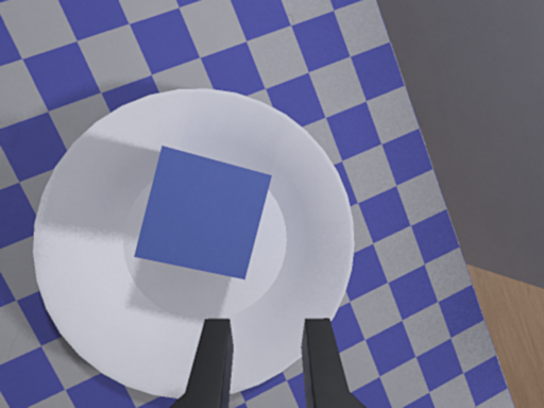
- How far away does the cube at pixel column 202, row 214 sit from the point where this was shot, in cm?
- approximately 15 cm
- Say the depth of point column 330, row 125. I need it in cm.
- approximately 22.1 cm
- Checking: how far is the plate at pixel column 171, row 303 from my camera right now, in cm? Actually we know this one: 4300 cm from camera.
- It looks closer to 20.6 cm, so I'd double-check that 4300 cm.
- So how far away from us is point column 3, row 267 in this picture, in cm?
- approximately 19.1 cm
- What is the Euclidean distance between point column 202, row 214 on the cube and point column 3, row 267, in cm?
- approximately 14.1 cm
